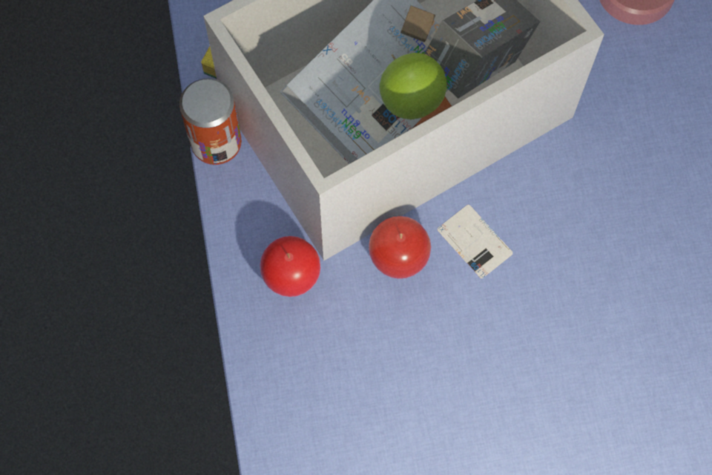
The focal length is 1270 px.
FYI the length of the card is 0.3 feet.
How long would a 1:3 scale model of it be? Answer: 0.1 feet.
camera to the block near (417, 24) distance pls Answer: Approximately 5.4 feet.
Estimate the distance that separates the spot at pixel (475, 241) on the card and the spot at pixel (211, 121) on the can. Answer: Approximately 1.3 feet.
